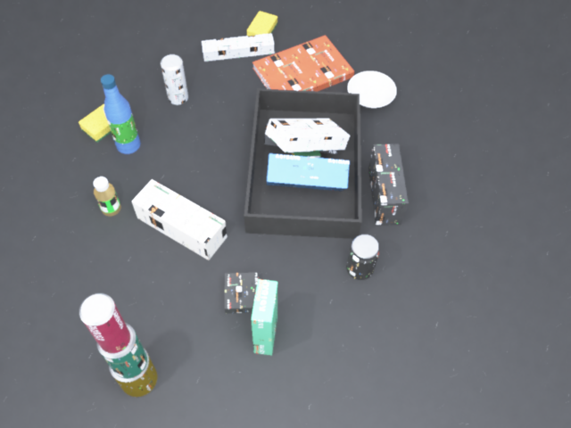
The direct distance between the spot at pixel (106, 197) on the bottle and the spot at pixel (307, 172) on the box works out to 0.45m.
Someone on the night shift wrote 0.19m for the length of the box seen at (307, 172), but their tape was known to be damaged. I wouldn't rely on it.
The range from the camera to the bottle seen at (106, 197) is 1.4m.
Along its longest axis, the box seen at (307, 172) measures 0.18m.
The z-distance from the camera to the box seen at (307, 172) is 1.41m.
